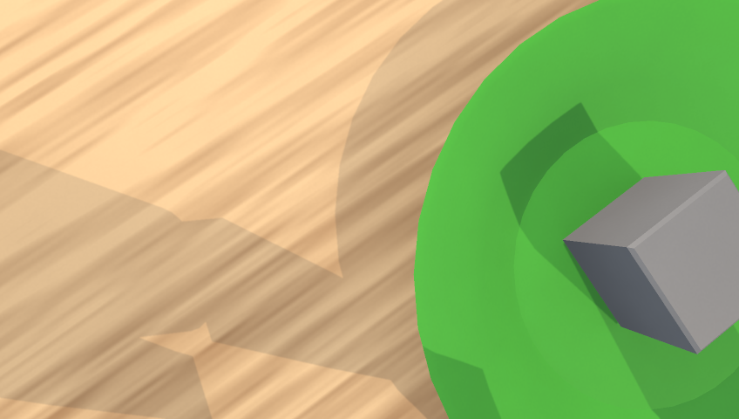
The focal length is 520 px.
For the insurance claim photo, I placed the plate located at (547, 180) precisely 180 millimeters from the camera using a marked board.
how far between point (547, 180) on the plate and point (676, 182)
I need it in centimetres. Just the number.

3.8

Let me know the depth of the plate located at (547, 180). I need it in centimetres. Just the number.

18

